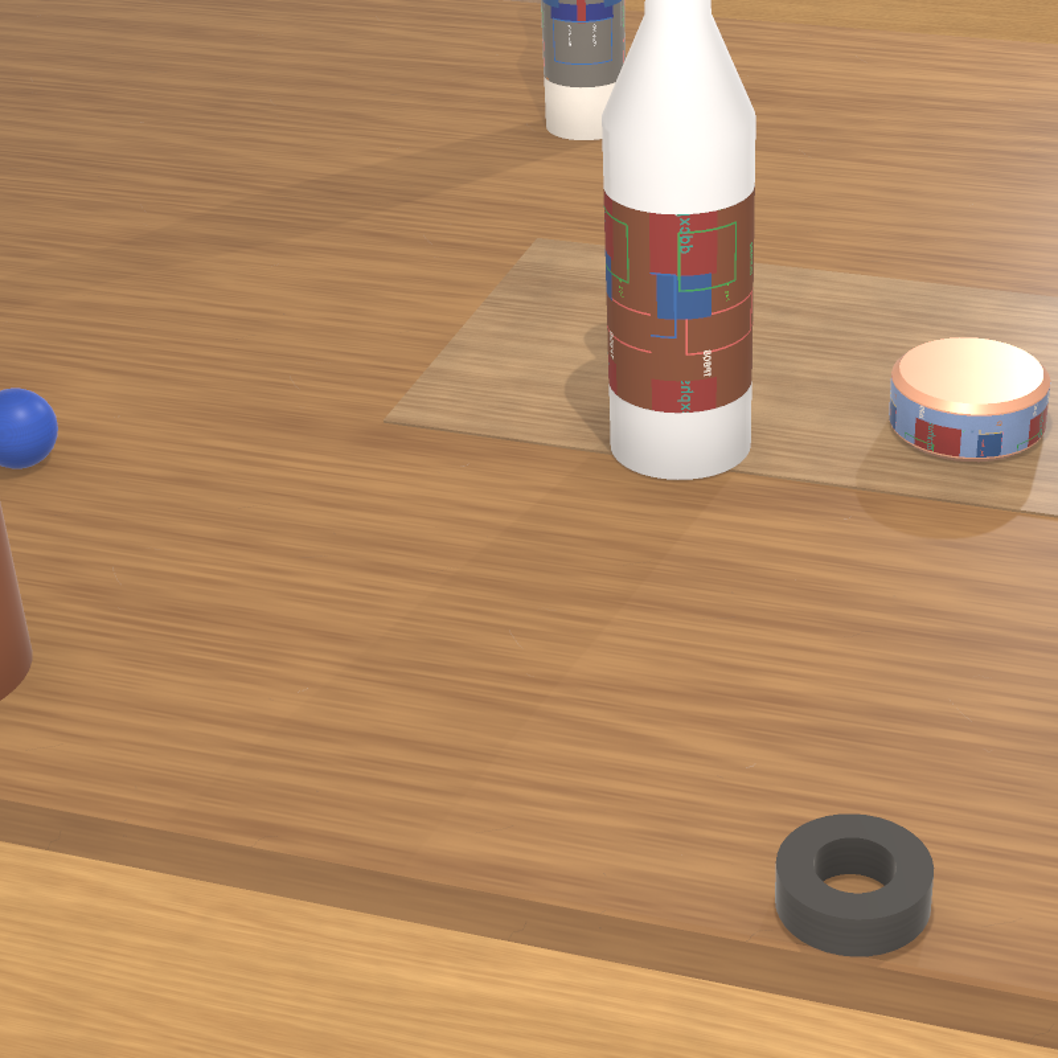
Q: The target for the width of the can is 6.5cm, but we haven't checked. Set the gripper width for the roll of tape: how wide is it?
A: 6cm
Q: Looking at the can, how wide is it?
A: 8.3cm
